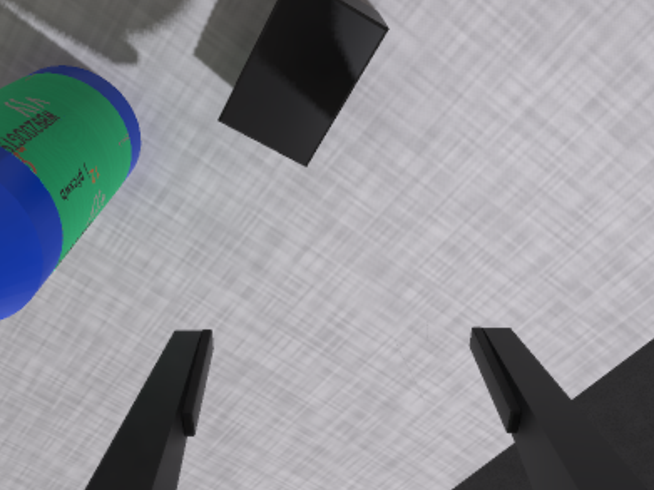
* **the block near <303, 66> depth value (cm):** 19.5
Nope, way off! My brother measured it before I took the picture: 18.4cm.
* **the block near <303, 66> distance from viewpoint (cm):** 18.4
